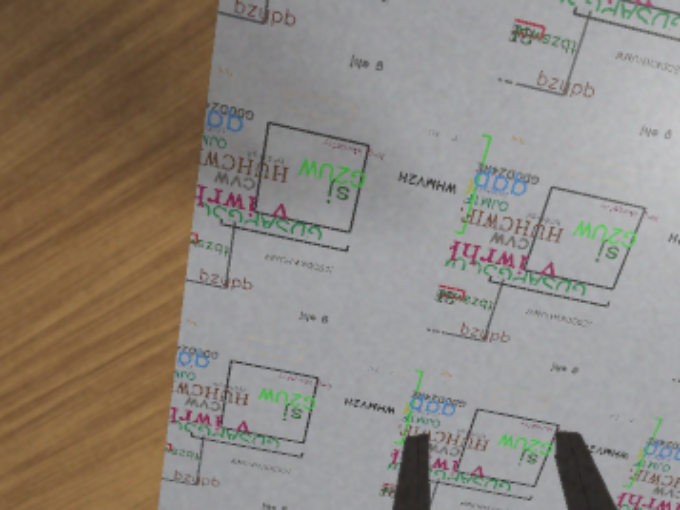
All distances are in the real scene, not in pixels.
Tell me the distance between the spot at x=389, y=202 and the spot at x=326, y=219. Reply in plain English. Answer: About 15 millimetres apart.
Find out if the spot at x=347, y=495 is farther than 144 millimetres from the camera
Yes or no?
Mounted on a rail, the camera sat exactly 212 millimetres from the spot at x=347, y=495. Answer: yes
